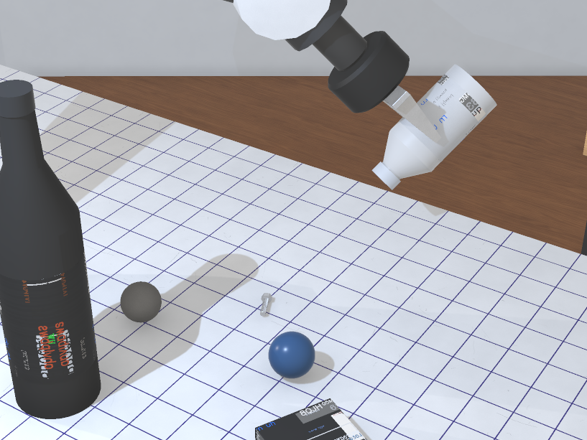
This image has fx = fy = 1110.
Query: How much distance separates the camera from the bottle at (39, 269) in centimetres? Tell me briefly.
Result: I'd say 88.4 cm.
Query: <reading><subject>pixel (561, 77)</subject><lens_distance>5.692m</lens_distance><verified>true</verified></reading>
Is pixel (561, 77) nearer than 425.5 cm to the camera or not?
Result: No
